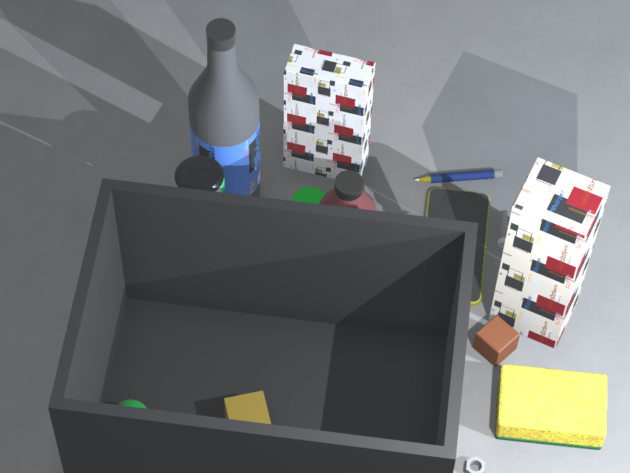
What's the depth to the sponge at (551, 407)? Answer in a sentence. The depth is 185 cm.
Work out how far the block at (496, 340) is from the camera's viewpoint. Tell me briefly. 189 cm from the camera.
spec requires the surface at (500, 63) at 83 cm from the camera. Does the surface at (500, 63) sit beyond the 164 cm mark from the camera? yes
